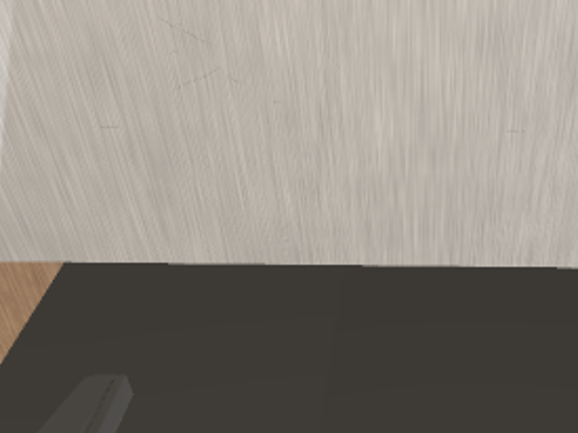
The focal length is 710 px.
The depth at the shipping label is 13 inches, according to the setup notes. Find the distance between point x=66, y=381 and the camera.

roughly 31.5 inches

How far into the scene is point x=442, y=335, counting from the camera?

roughly 30.5 inches

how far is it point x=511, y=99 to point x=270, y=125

roughly 7 inches

